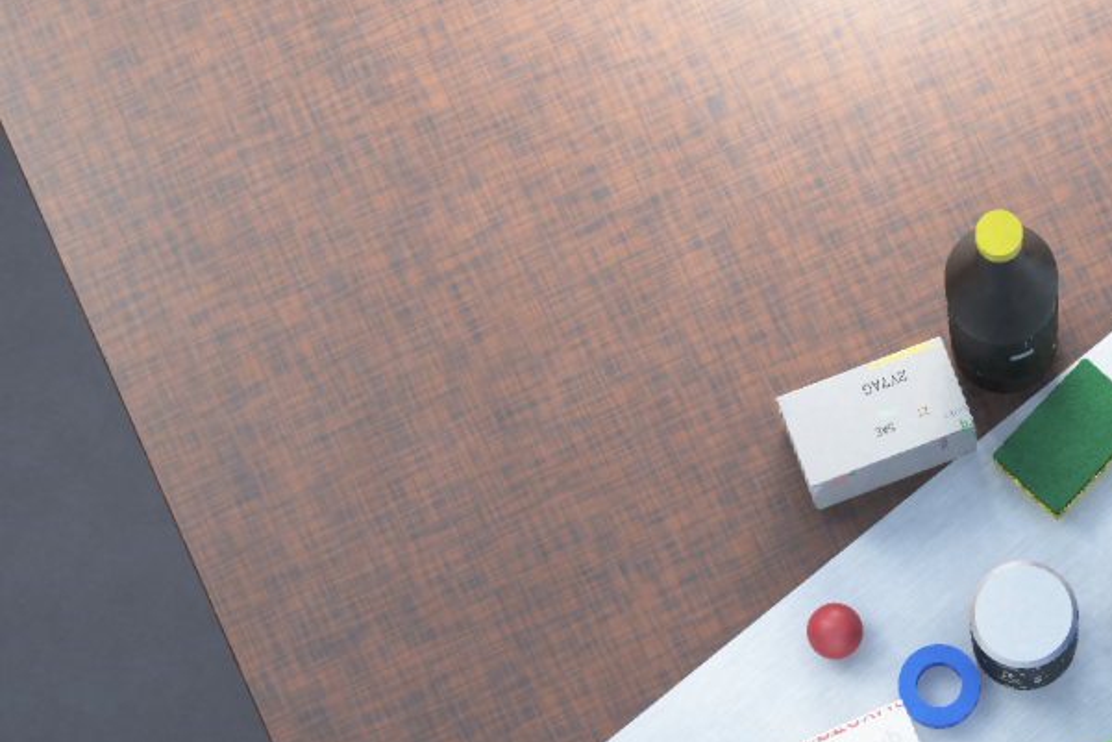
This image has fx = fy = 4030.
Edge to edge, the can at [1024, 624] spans 0.07 metres.
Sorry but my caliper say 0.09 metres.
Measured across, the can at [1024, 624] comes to 0.09 metres.
